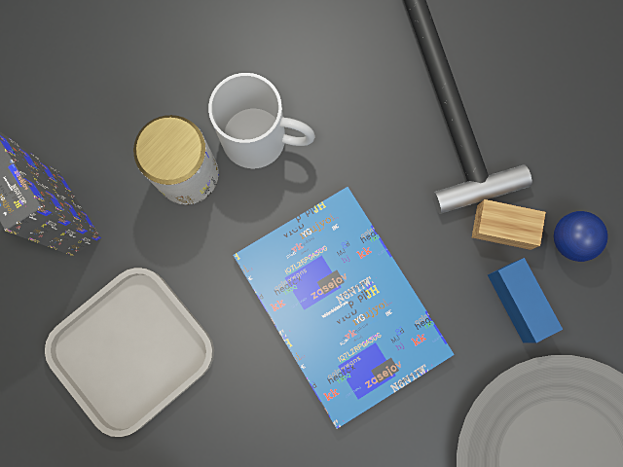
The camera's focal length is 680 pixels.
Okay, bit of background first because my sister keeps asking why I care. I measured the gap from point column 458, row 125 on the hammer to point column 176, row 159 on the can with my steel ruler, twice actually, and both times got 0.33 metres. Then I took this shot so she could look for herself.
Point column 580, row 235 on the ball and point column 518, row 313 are 0.11 metres apart.
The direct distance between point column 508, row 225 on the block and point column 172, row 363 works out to 0.41 metres.
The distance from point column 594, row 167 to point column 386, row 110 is 0.26 metres.
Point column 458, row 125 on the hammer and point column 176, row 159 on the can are 0.33 metres apart.
